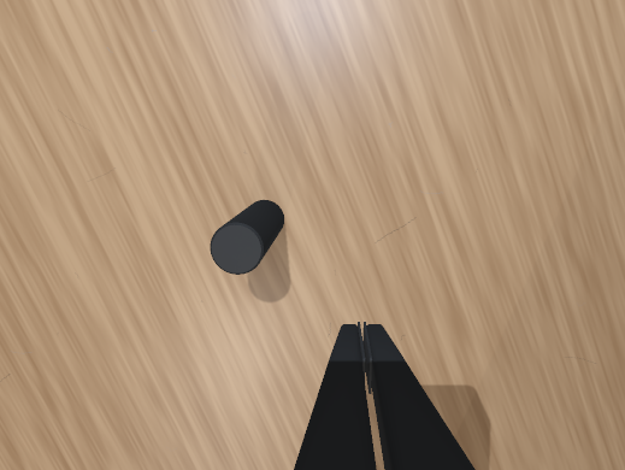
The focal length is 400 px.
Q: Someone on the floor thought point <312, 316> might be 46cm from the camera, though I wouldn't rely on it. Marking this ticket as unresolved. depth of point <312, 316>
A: The distance from the camera to point <312, 316> is 25cm.
